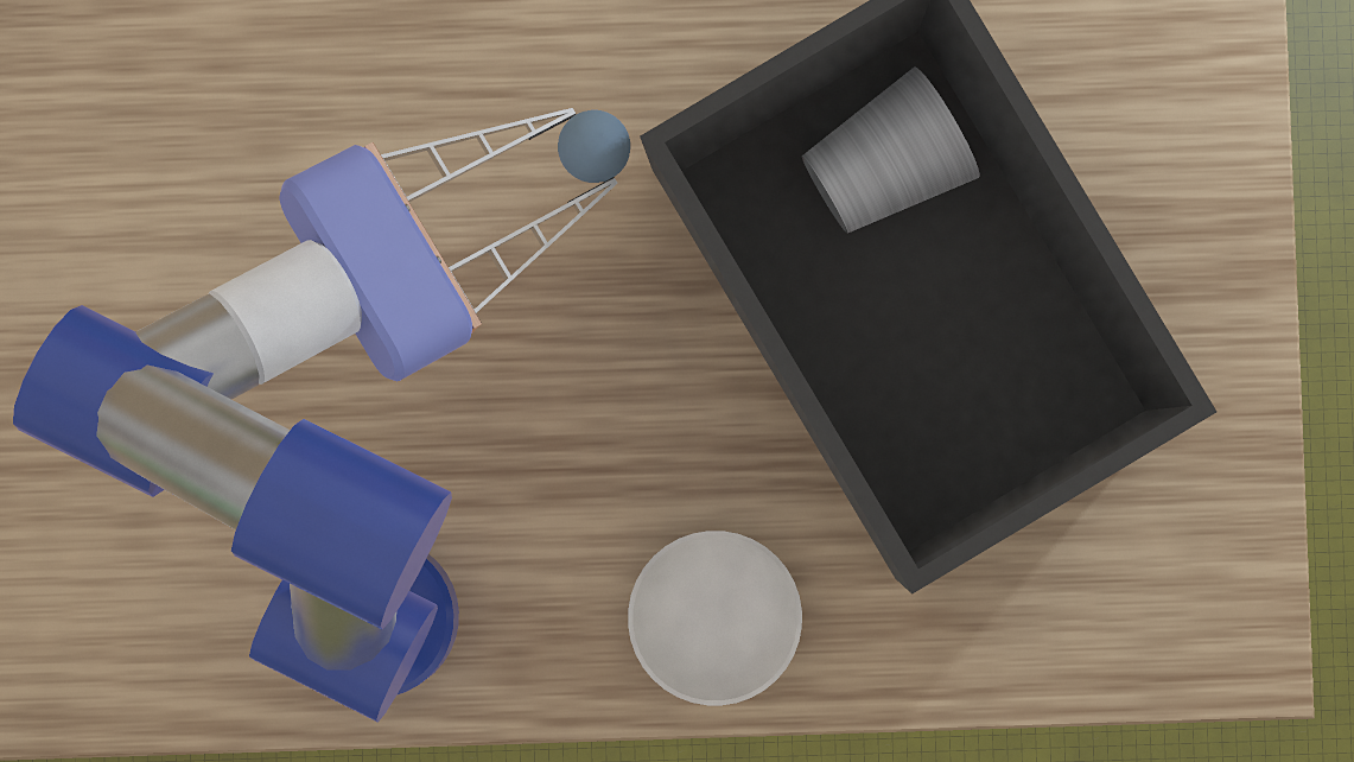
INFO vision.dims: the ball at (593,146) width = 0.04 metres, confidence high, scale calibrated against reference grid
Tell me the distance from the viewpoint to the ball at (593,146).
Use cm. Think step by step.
True size: about 4.0 cm (given)
Edges: (558, 146), (629, 146)
Apparent size = 629 - 558 = 71 px
Focal length: about 2470 px
Distance = focal length * true size / apparent size = 2470 * 4.0 / 71 = 139.2 cm
